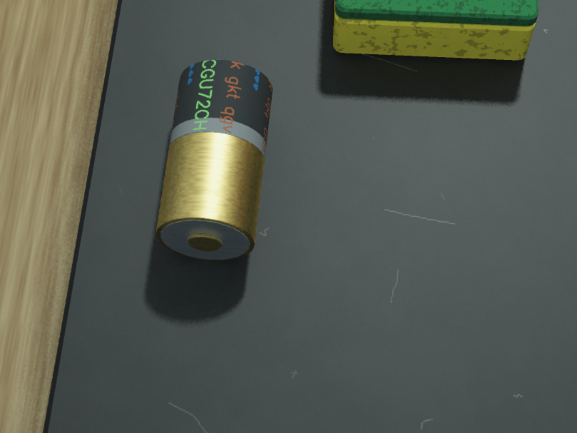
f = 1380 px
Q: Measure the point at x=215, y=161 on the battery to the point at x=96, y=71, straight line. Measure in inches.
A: roughly 31.7 in
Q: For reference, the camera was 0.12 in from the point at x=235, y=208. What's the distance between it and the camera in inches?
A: It looks closer to 17.6 in, so I'd double-check that 0.12 in.
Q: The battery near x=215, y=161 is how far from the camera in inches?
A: roughly 17.8 in
